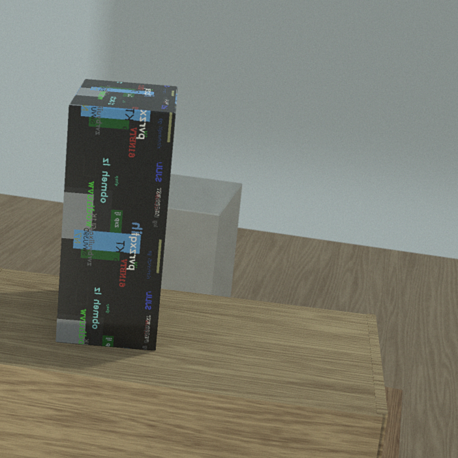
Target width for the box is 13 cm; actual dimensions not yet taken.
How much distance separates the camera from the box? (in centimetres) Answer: 66.1
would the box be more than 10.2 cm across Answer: No.
